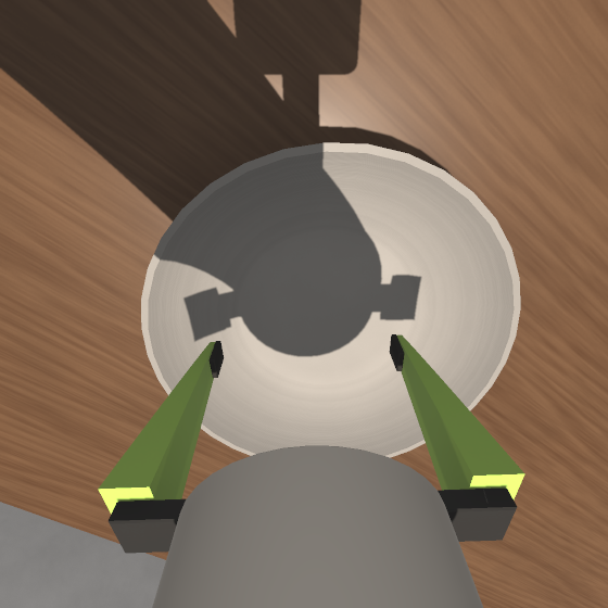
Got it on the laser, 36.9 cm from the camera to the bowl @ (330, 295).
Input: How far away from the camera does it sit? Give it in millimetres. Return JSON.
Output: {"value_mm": 369}
